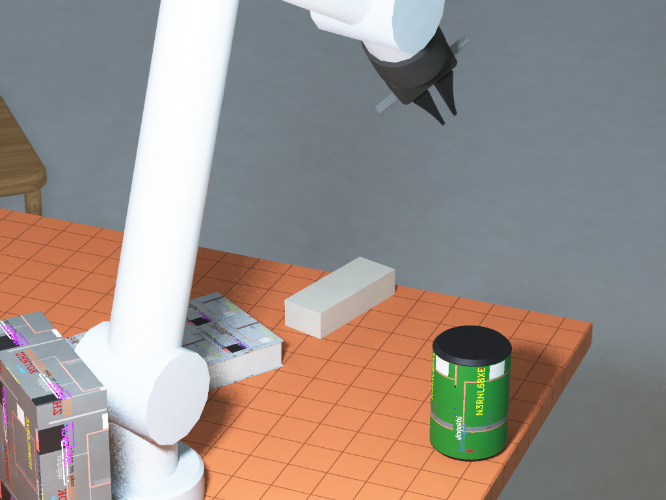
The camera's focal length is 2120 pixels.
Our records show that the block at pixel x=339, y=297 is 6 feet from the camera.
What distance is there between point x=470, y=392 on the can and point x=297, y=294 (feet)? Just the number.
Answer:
0.9
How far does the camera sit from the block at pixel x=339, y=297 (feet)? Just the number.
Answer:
6
